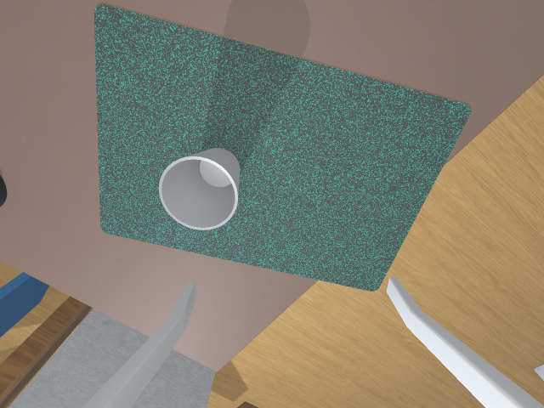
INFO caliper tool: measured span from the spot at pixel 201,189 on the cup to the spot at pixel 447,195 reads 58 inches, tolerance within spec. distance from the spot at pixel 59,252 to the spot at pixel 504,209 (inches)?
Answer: 75.6 inches
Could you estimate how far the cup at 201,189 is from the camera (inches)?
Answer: 15.3 inches
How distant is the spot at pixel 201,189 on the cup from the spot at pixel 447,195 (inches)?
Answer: 58 inches
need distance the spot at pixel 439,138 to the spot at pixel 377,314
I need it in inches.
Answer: 67 inches
